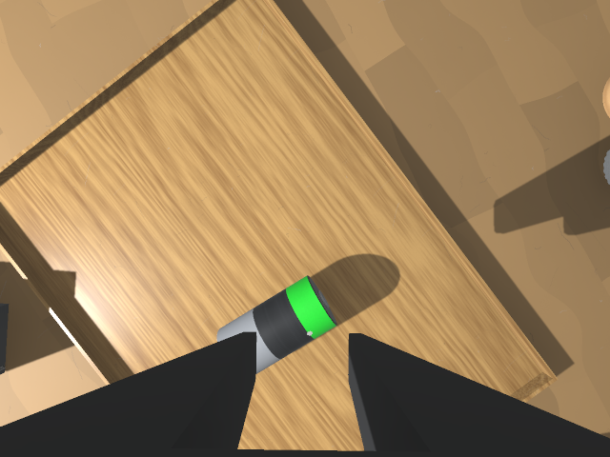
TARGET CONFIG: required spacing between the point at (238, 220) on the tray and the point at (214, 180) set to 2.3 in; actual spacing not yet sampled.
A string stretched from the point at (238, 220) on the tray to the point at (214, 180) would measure 1.1 in.
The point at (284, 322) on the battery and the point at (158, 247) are 3.8 in apart.
